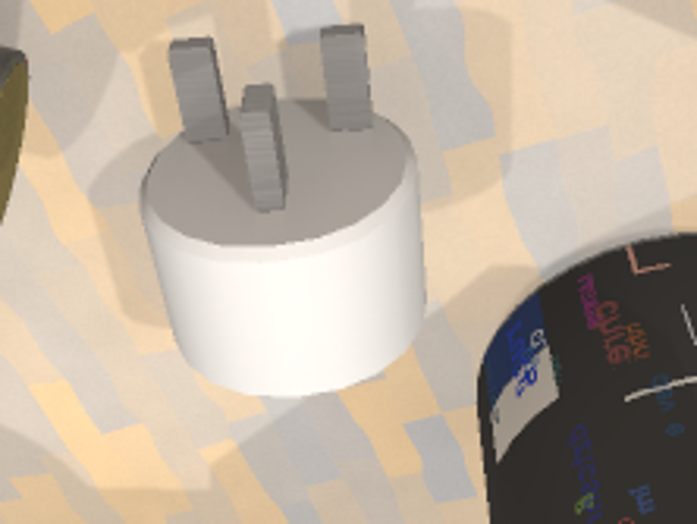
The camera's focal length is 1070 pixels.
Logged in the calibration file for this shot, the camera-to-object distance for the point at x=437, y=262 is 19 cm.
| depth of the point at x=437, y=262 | 19 cm |
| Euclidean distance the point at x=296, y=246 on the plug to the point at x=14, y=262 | 7 cm |
